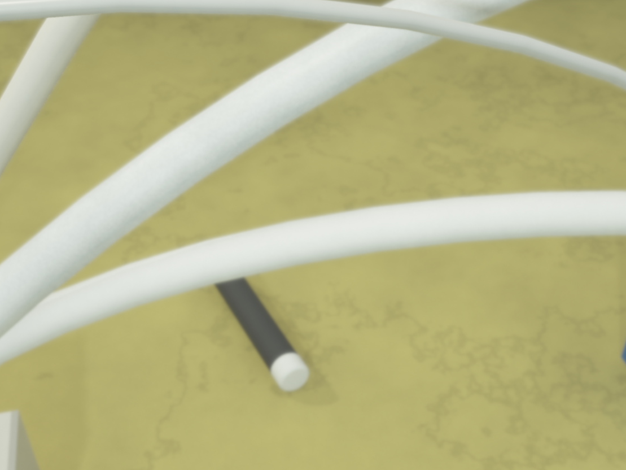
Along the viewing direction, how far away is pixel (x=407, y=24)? 13 centimetres
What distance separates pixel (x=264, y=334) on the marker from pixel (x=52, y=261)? 16.1 centimetres
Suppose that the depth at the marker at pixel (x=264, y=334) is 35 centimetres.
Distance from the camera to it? 35 centimetres
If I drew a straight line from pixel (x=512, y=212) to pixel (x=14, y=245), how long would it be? 30.2 centimetres
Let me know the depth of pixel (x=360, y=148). 49.7 centimetres
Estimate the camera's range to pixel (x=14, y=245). 42.2 centimetres
